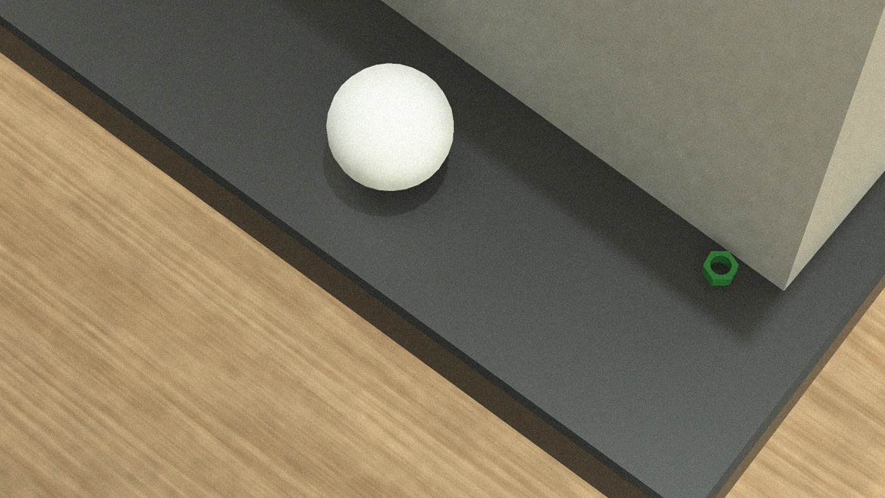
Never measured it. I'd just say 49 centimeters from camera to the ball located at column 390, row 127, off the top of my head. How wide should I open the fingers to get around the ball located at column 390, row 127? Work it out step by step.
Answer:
Depth ≈ 62.5 cm
Edge pixels: (327, 136), (452, 118)
Size in pixels = sqrt((452 - 327)^2 + (136 - 118)^2) = 126 px
Focal length ≈ 2030 px
Real size = depth * size in pixels / focal length = 62.5 * 126 / 2030 = 3.9 cm
